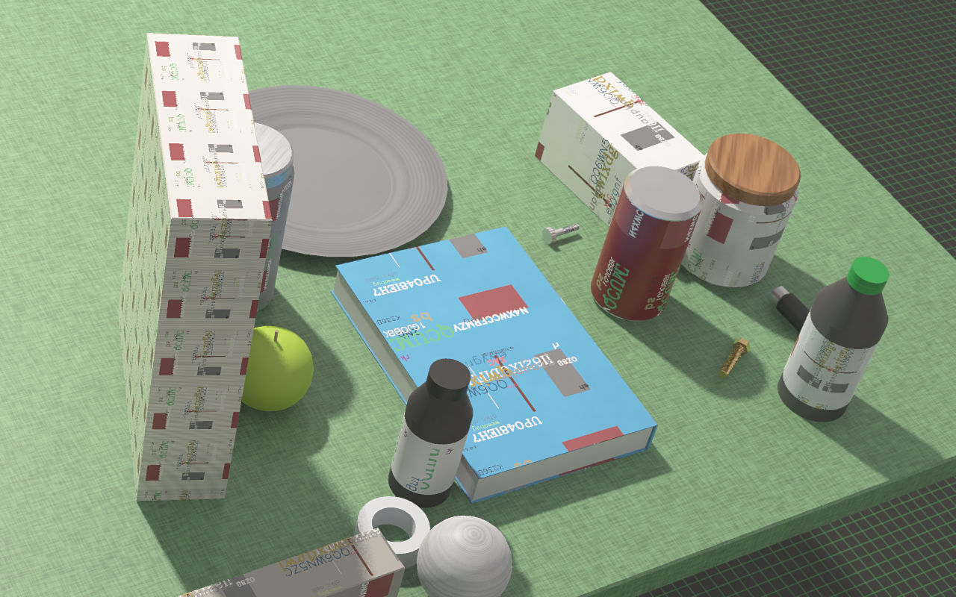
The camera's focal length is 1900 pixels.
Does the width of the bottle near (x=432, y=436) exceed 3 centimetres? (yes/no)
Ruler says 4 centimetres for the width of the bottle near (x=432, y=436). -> yes
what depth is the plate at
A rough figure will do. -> 139 centimetres
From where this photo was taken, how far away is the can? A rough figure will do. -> 129 centimetres
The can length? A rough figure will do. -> 11 centimetres
